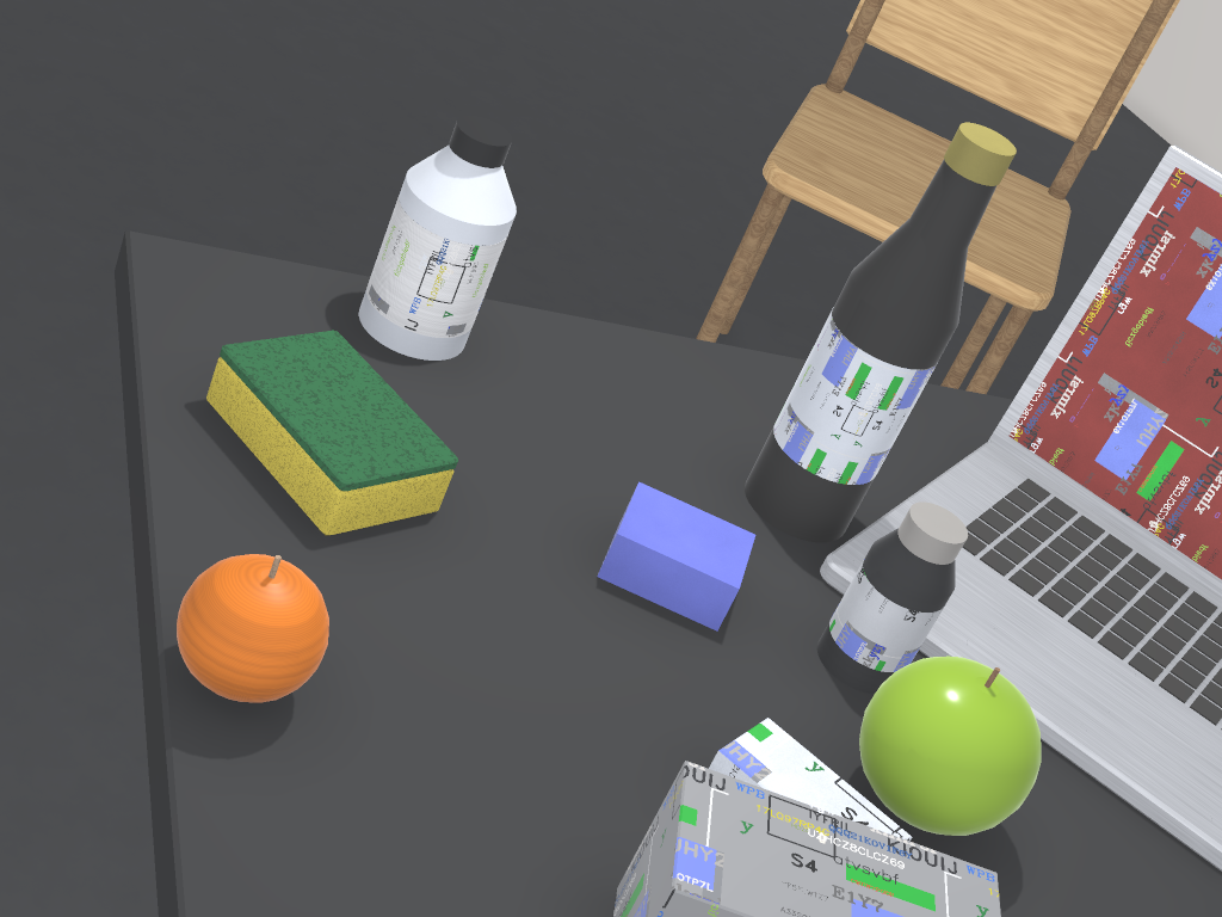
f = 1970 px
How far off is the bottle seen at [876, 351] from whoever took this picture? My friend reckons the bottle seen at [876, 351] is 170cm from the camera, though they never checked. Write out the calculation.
Physical size ≈ 23.5 cm
Edges: (786, 533), (989, 129)
Apparent size = √((989 - 786)² + (533 - 129)²) = 452 px
Distance = focal length · physical size / apparent size = 1970 · 23.5 / 452 = 102.4 cm
